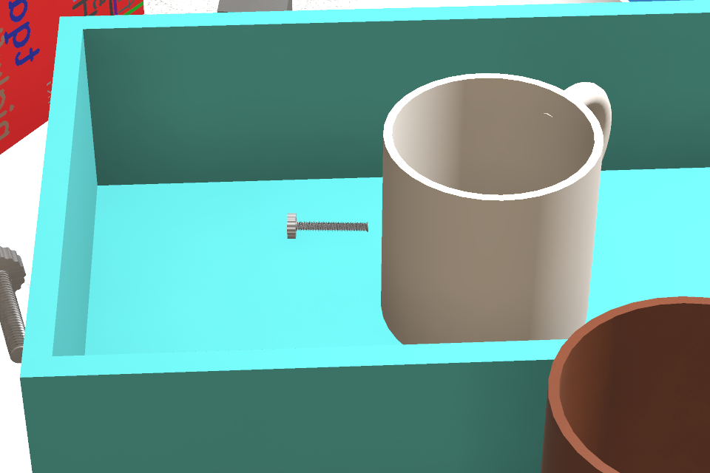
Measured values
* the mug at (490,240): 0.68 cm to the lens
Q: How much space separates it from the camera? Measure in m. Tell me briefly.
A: About 0.68 m, going by the photo. Is 0.68 cm a typo?
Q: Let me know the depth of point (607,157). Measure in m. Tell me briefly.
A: The camera is 0.807 m from point (607,157).
